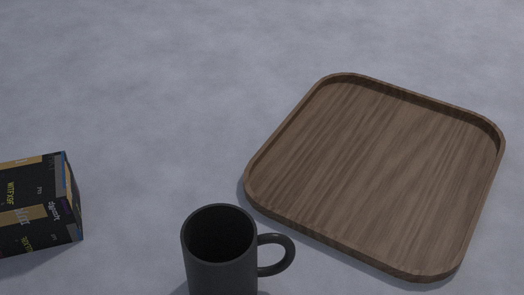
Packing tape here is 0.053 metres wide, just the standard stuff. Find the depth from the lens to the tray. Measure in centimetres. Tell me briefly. Somewhere near 64.7 cm.
